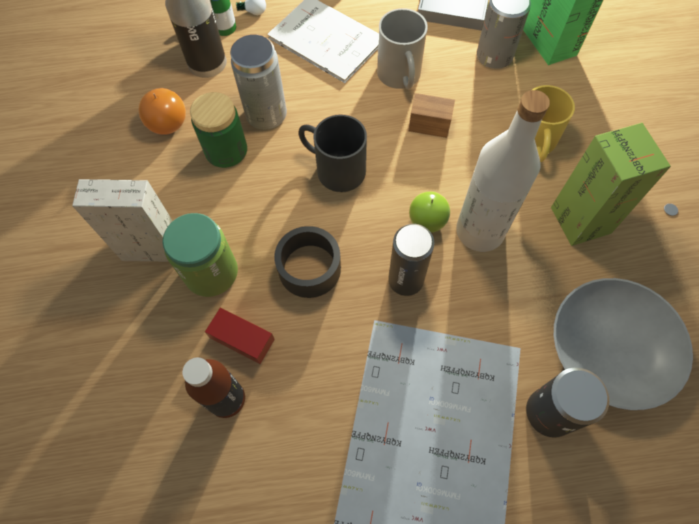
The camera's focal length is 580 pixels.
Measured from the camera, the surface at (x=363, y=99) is 100.2 centimetres away.
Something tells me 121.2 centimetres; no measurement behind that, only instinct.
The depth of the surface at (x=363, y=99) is 100.2 centimetres.
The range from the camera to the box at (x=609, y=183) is 74 centimetres.
